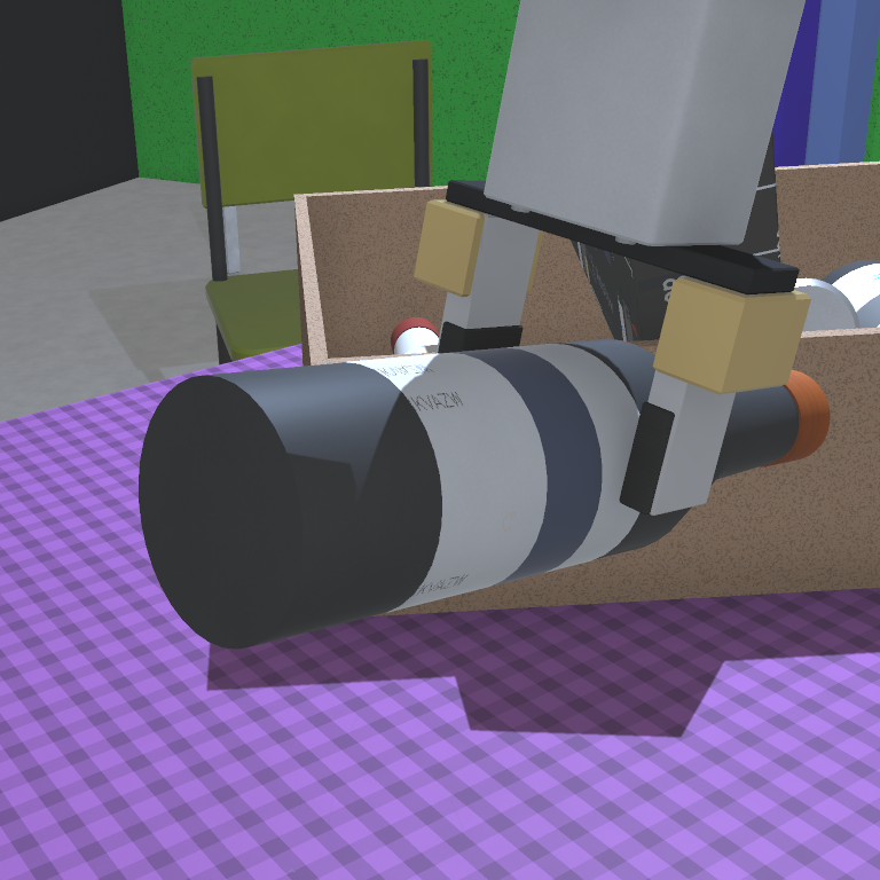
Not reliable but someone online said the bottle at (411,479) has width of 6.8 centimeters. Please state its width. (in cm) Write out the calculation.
Distance from the camera ~ 31.1 cm
Edge pixels: (378, 359), (436, 599)
Span in pixels = sqrt((436 - 378)**2 + (599 - 359)**2) = 247 px
Focal length ~ 1340 px
Physical span = distance from the camera * span in pixels / focal length = 31.1 * 247 / 1340 = 5.7 cm
